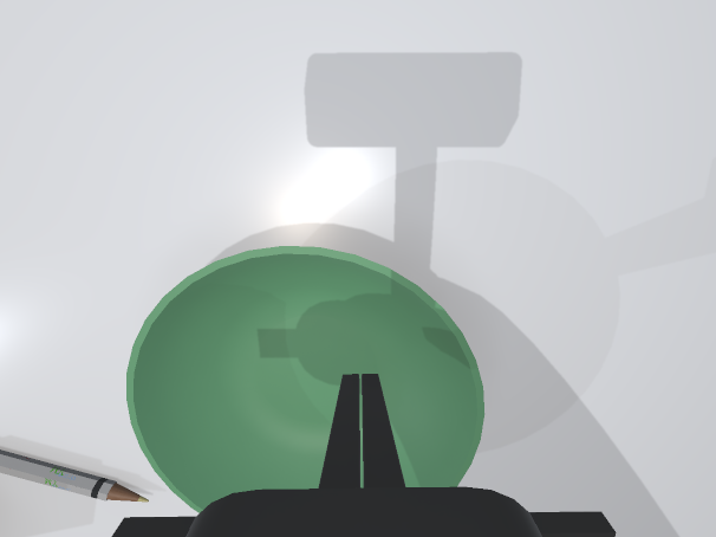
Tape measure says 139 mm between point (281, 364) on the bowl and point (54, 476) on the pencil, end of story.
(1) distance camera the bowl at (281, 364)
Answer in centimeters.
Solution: The depth is 17.2 centimeters.
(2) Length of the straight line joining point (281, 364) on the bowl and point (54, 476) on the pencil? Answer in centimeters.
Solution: Using the given value, 13.9 centimeters.
